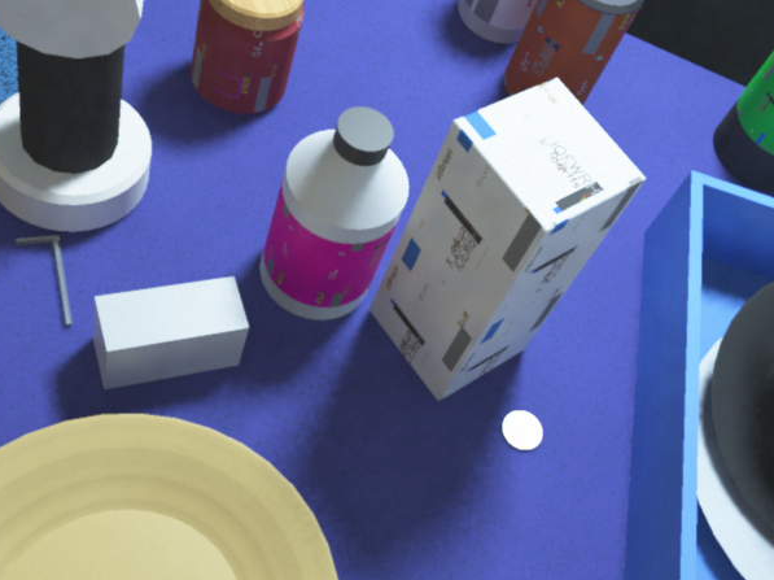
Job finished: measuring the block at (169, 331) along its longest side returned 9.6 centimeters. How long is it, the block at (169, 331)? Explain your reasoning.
Physical span ≈ 9.6 cm (your figure)
There's nothing to calculate: the length is 9.6 cm.
